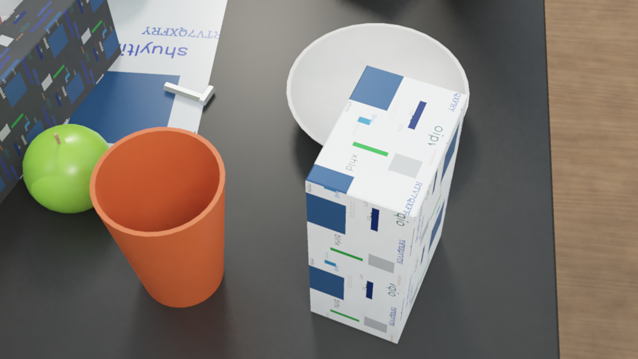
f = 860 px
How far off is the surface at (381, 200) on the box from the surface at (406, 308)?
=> 130 millimetres
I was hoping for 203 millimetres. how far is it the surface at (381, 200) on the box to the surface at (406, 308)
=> 130 millimetres
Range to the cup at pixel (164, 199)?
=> 586 millimetres
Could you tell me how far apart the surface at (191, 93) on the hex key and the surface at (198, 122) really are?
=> 26 millimetres
